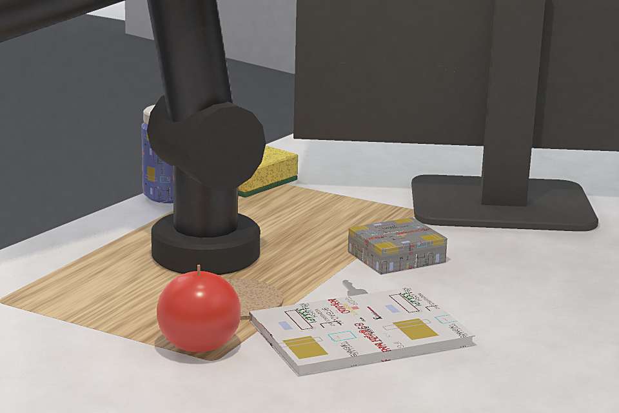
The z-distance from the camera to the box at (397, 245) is 1310mm.
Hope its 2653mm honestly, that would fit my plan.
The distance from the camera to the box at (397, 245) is 1310mm.
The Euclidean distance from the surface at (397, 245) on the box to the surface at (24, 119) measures 4208mm.
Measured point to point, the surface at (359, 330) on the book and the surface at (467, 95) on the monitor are 440mm apart.
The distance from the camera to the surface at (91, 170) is 4653mm.
